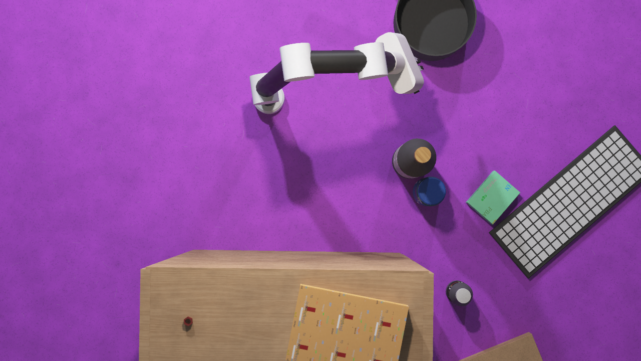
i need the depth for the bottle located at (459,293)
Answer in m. roughly 2.13 meters
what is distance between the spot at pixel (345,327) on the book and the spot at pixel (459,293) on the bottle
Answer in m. roughly 0.58 meters
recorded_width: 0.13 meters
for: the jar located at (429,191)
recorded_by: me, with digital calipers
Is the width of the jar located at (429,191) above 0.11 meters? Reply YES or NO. YES
